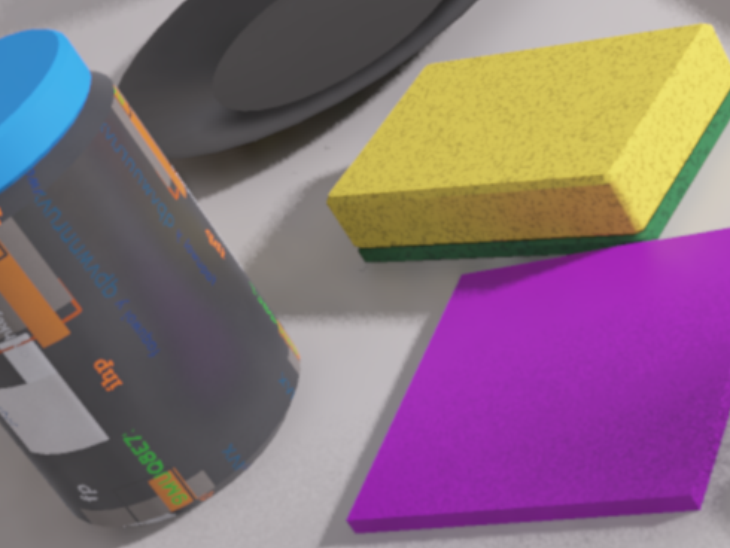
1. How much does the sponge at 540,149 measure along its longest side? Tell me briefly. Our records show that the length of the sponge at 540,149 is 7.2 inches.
It's 7.2 inches long.
